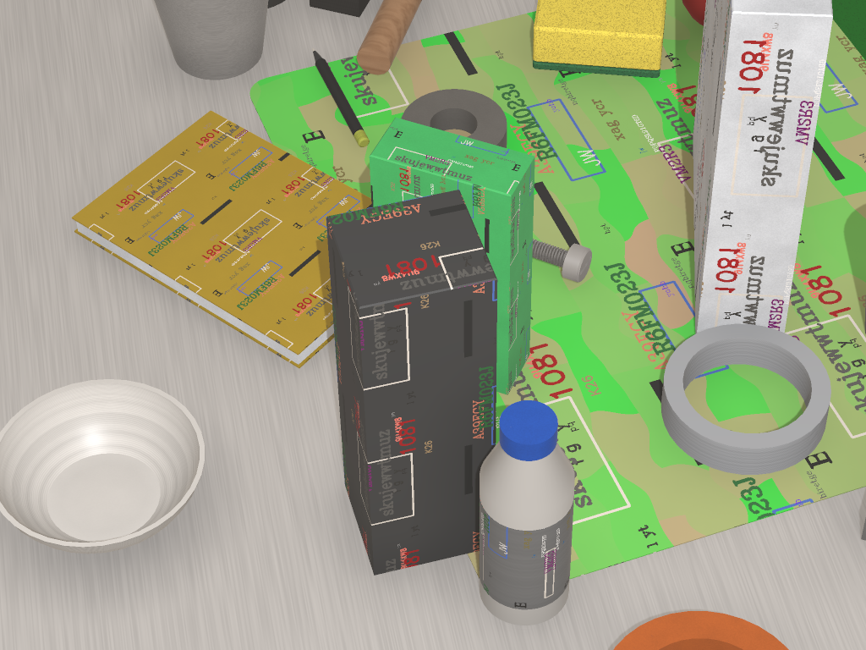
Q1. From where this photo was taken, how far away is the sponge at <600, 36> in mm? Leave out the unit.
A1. 1480

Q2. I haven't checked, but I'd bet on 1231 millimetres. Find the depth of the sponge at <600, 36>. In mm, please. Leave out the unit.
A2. 1480

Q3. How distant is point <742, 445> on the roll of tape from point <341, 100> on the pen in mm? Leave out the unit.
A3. 406

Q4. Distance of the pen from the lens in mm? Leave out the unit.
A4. 1478

